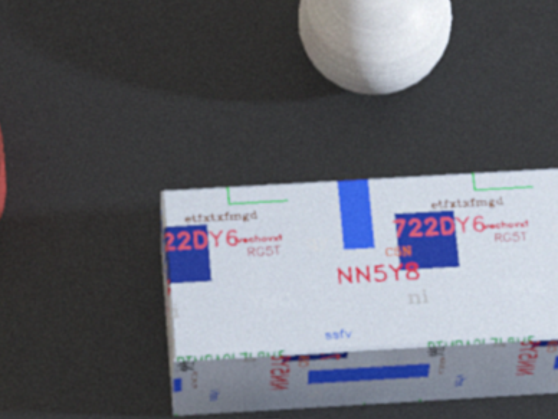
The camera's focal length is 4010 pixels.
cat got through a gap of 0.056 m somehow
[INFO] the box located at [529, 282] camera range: 1.002 m
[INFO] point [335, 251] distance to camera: 1.005 m
